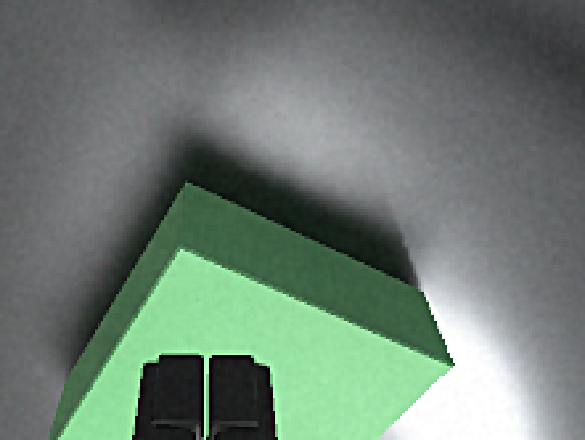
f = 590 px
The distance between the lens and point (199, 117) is 180 millimetres.
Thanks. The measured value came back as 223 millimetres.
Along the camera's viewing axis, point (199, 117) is 223 millimetres out.
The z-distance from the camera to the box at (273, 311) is 224 millimetres.
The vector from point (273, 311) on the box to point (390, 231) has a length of 69 millimetres.
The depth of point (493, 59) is 223 millimetres.
